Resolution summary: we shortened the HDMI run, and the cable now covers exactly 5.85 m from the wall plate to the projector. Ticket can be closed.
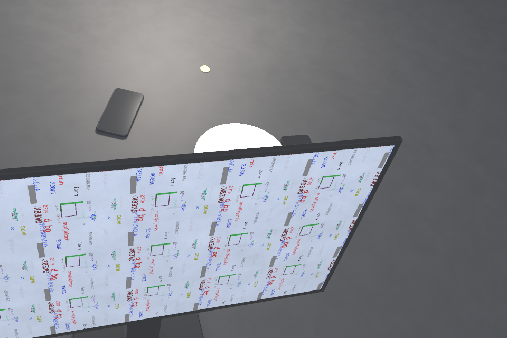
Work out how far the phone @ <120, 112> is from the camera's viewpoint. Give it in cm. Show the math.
Physical size ≈ 7.4 cm
Edges: (106, 106), (134, 118)
Size in pixels = √((134 - 106)² + (118 - 106)²) = 30 px
Focal length ≈ 590 px
Distance from the camera = focal length × physical size / size in pixels = 590 × 7.4 / 30 = 145.5 cm
